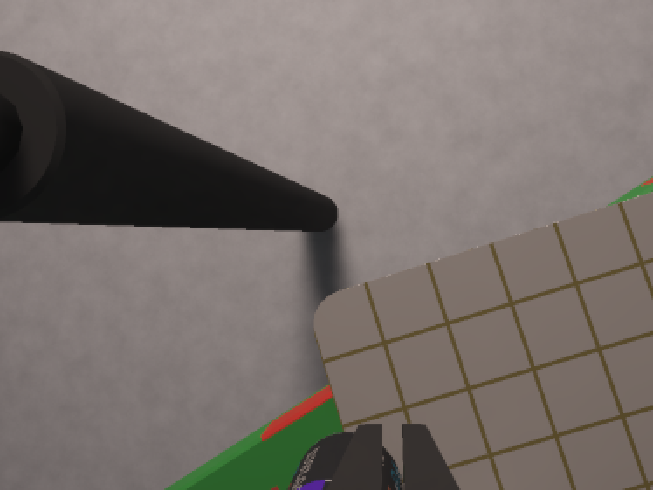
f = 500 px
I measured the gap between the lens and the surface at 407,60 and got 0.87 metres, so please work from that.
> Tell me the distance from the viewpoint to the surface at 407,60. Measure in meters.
0.87 metres
